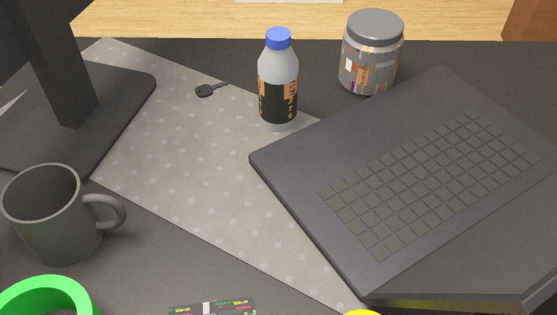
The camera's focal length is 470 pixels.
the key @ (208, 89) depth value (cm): 68.6
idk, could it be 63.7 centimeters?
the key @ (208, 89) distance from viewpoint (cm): 68.6
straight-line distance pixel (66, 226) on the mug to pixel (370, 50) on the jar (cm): 42.3
